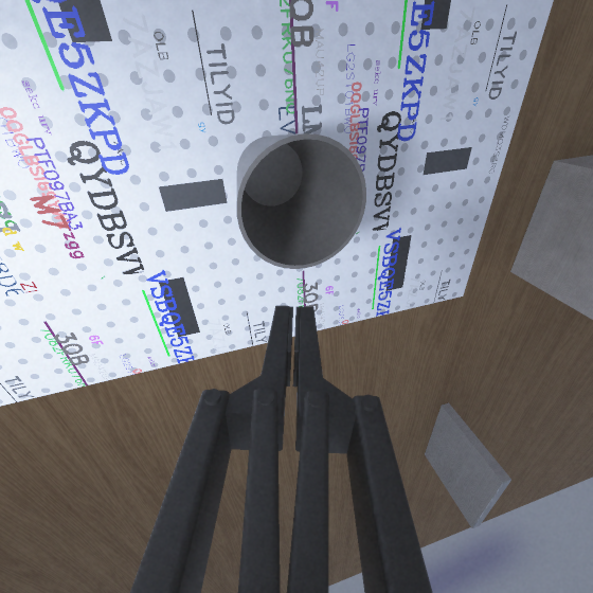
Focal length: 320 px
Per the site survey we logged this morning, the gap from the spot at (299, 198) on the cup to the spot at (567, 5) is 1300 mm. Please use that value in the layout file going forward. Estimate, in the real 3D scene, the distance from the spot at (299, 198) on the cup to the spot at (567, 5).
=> 1300 mm.
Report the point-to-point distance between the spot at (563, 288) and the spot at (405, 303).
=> 1277 mm.
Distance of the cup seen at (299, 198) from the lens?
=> 326 mm.
